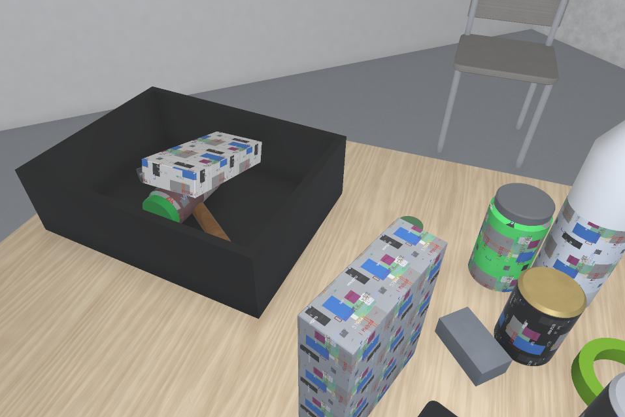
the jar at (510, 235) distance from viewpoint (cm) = 57.6
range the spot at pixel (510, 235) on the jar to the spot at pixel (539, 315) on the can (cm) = 11.2
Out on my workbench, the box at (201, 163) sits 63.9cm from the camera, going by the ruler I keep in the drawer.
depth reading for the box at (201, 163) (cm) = 63.9
